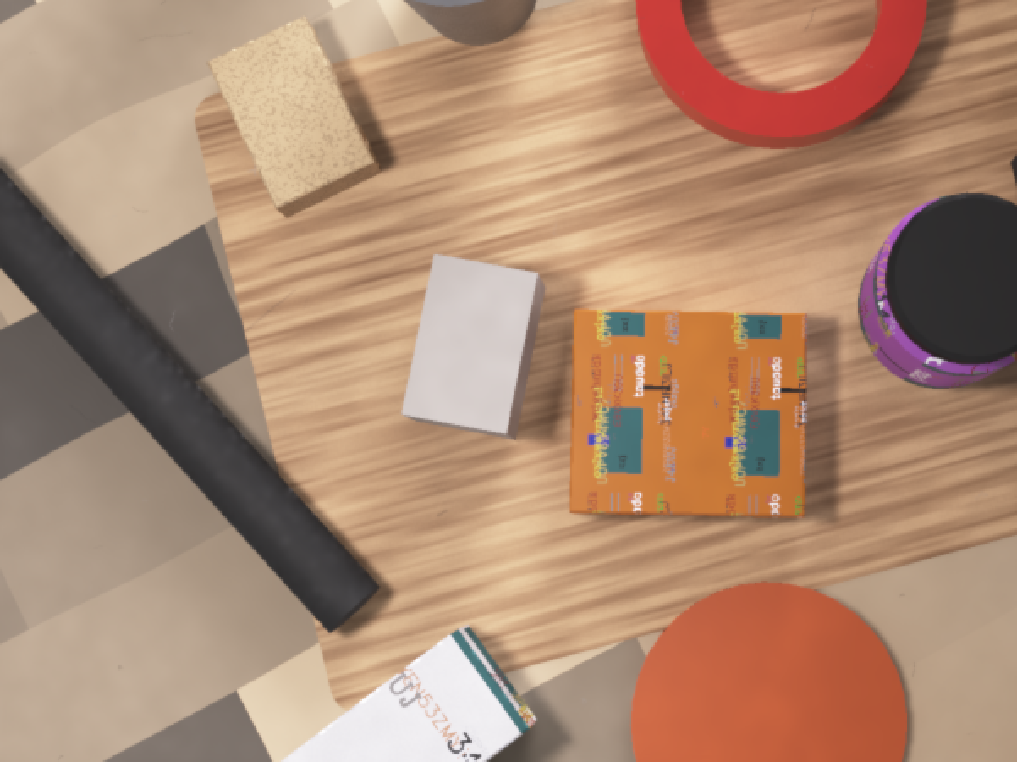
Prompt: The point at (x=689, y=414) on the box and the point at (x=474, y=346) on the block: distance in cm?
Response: 8.2

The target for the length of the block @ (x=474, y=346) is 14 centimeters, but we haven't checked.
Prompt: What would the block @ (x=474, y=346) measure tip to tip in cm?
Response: 5.9

